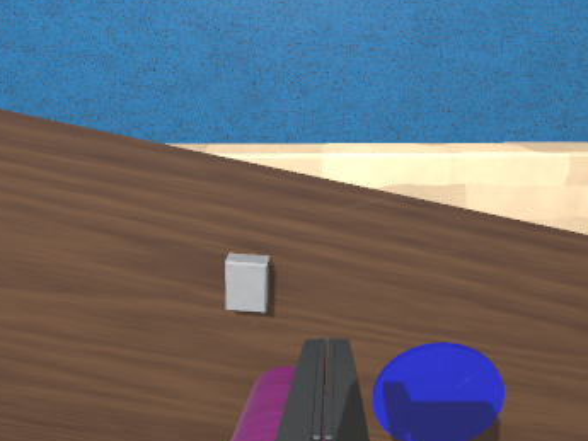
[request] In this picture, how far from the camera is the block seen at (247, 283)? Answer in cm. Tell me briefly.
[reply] 26.1 cm from the camera.
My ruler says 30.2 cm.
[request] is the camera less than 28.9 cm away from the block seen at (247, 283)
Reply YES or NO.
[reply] NO.
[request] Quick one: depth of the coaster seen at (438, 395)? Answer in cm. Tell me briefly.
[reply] 33.4 cm.
